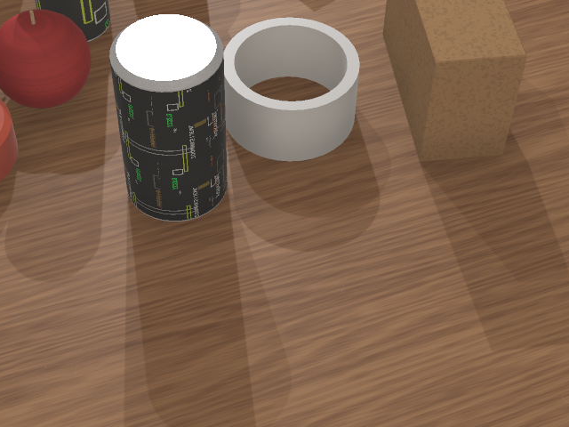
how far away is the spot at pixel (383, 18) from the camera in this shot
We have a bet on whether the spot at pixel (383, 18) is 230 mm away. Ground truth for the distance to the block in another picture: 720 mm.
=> 841 mm
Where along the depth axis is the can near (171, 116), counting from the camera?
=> 629 mm
